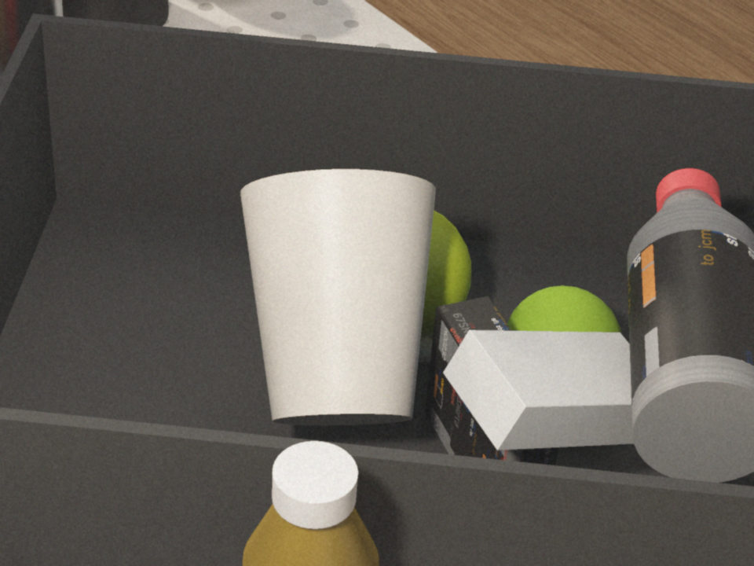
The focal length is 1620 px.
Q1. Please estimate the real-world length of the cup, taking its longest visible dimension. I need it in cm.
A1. about 11.8 centimeters

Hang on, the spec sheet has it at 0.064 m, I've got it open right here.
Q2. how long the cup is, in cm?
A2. 6.4 centimeters

